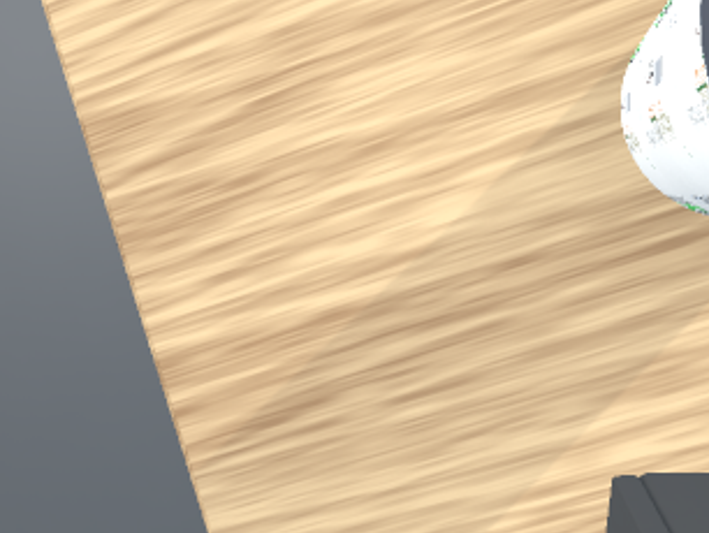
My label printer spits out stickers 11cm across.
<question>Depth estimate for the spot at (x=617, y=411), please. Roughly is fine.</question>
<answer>26cm</answer>
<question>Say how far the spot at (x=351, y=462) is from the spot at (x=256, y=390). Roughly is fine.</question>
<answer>3cm</answer>
